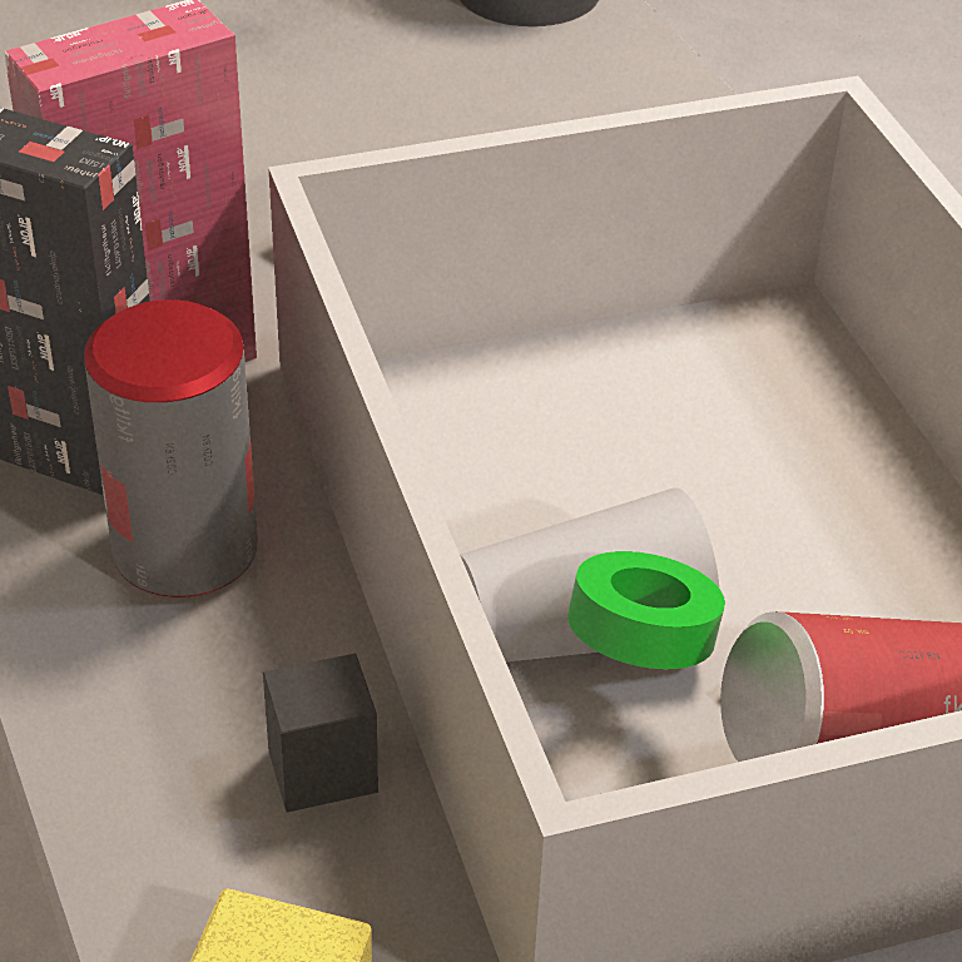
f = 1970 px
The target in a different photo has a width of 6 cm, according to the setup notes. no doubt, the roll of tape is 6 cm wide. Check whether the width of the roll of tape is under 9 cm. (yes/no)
yes
